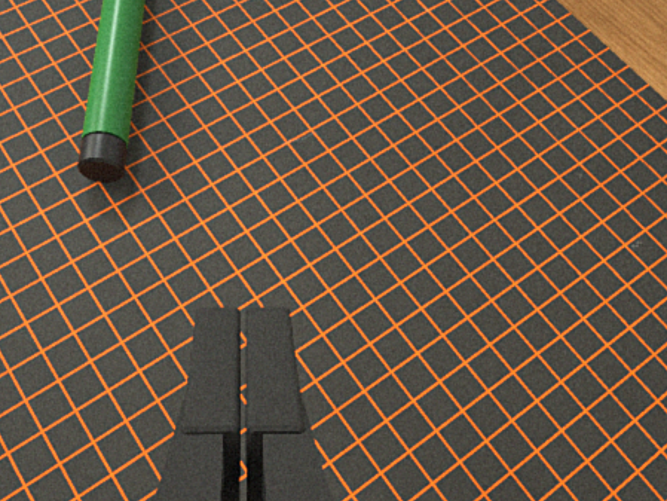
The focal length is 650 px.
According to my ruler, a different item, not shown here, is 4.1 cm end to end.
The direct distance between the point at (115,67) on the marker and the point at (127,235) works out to 6.1 cm.
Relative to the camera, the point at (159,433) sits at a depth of 19 cm.
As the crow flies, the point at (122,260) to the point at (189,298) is 2.6 cm.
